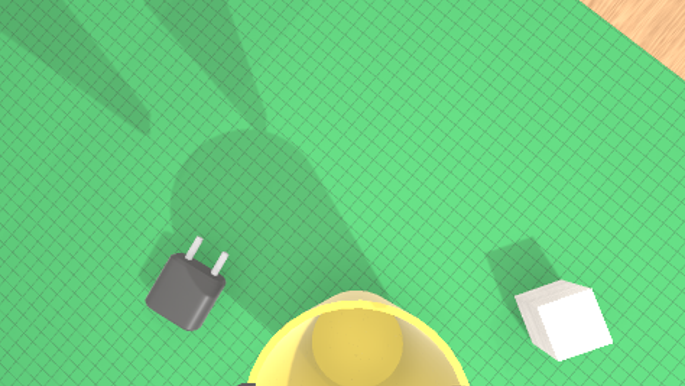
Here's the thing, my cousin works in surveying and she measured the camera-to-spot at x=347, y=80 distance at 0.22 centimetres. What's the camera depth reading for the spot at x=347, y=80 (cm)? It looks closer to 24.9 centimetres, so I'd double-check that 0.22 centimetres.
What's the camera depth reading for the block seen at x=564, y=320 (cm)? Approx. 20.4 centimetres.
